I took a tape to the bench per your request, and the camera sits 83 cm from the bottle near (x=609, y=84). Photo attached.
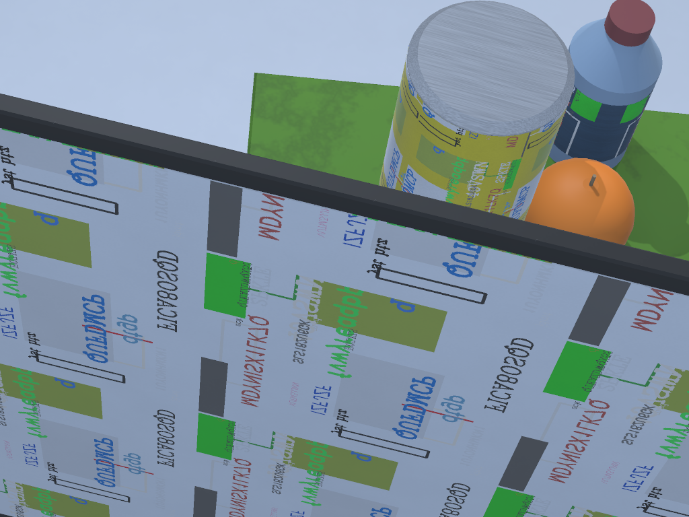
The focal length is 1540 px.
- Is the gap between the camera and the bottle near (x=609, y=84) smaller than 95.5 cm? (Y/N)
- Y
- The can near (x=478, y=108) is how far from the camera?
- about 54.2 cm
